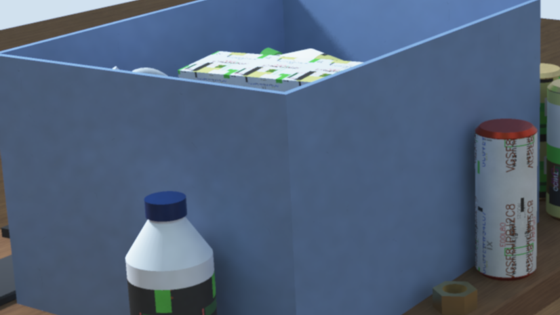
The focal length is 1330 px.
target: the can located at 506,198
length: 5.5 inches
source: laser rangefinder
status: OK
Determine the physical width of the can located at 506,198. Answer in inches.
2 inches
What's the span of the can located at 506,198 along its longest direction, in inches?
5.5 inches
